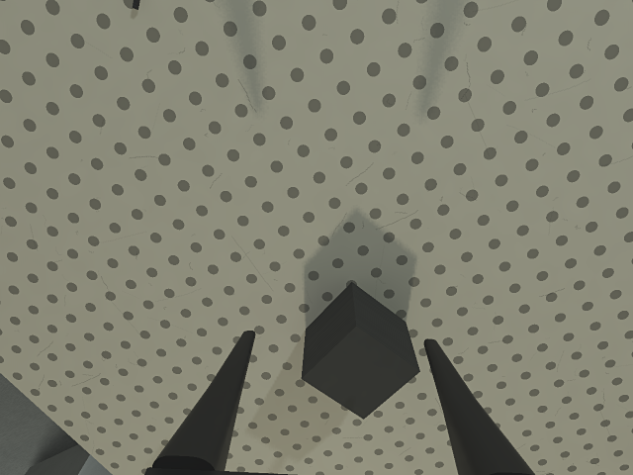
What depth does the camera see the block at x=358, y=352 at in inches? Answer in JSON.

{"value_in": 9.2}

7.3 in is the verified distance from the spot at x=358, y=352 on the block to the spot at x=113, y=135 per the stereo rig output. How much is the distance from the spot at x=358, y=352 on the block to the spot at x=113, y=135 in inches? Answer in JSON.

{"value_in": 7.3}

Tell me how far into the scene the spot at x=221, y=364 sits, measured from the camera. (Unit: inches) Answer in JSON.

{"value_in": 11.8}

